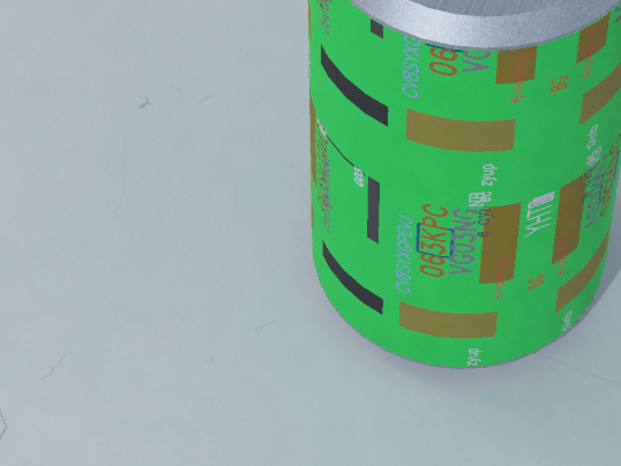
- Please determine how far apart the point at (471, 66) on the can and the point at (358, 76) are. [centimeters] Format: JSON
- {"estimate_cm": 2.8}
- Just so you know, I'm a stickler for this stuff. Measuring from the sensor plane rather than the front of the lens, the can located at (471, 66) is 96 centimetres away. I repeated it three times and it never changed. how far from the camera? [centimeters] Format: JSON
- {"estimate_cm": 96}
